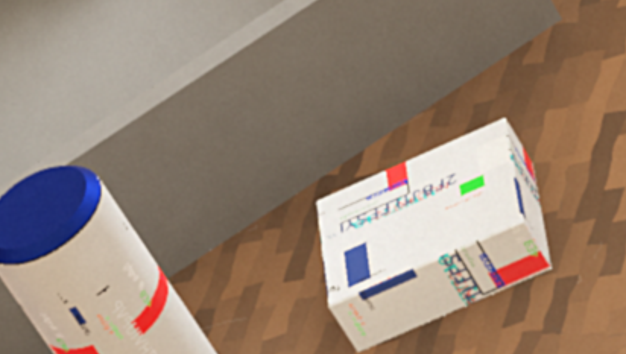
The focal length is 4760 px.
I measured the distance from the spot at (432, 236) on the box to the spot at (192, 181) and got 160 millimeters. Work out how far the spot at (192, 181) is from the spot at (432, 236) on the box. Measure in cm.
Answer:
16
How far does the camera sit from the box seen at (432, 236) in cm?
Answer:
220
